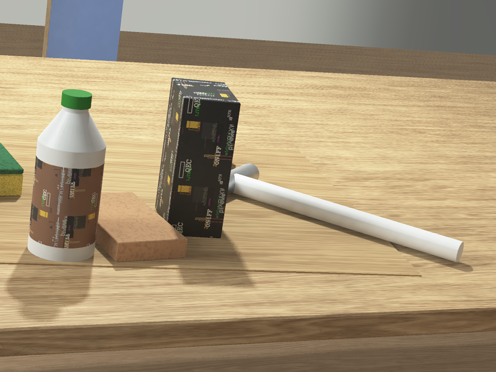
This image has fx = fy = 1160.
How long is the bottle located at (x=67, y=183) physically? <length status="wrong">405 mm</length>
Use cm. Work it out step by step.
Depth ≈ 117.0 cm
Opposite edges: (60, 261), (77, 89)
Size in the image = √((77 - 60)² + (261 - 89)²) = 173 px
Real size = depth × size in the image / focal length = 117.0 × 173 / 1160 = 17.4 cm
